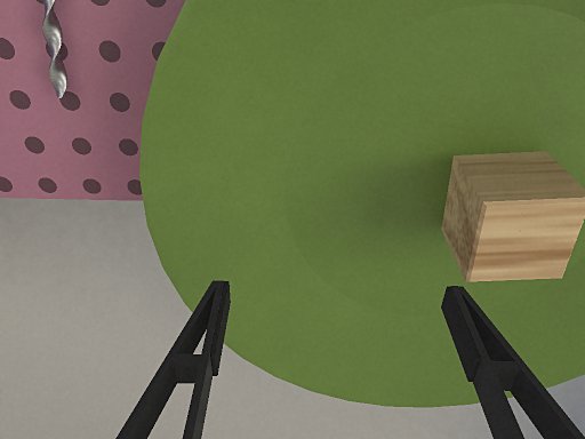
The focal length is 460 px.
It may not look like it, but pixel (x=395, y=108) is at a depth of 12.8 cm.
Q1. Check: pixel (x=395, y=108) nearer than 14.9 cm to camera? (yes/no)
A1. Yes.

